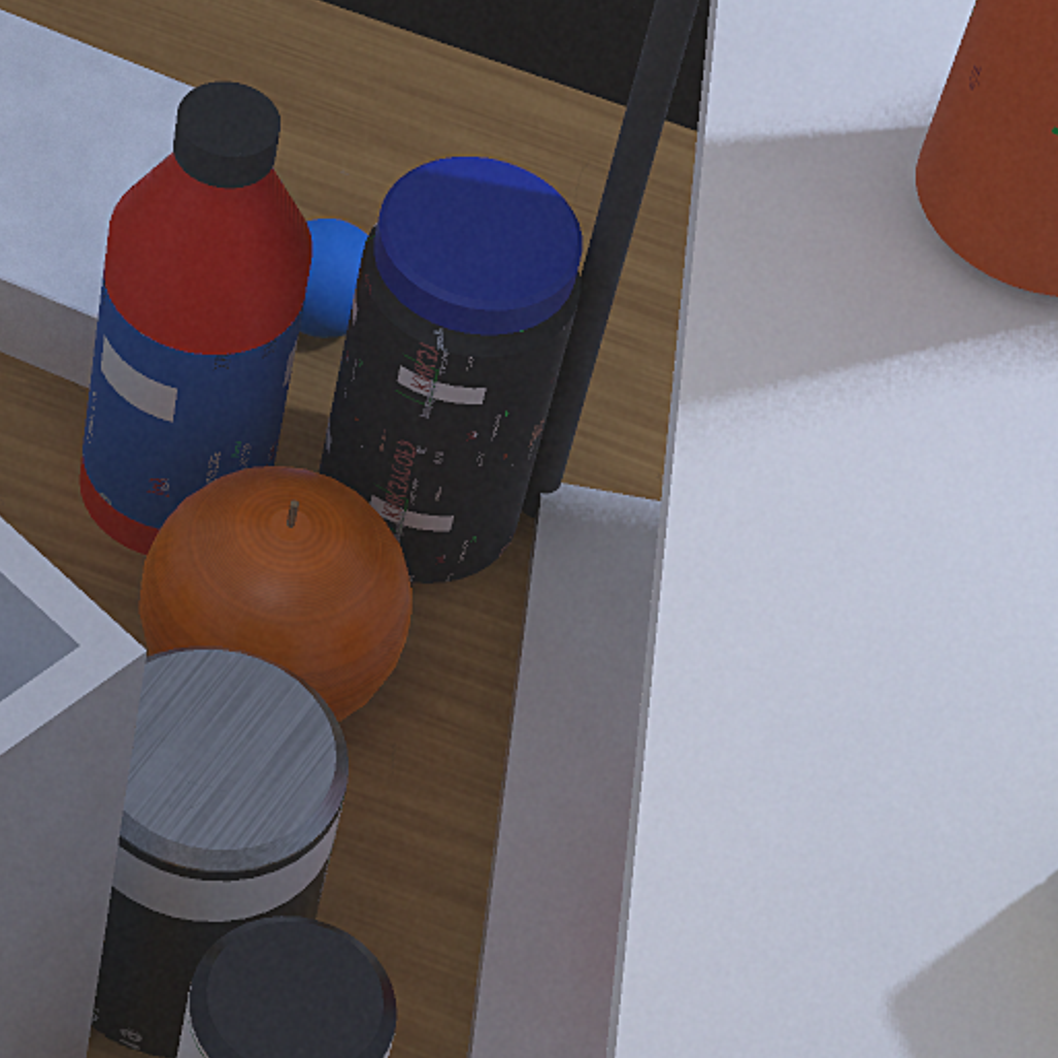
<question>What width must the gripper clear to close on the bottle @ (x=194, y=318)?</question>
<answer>5.9 centimetres</answer>
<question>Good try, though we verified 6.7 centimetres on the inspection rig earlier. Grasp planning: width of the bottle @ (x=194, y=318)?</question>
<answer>6.7 centimetres</answer>
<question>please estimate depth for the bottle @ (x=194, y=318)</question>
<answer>122 centimetres</answer>
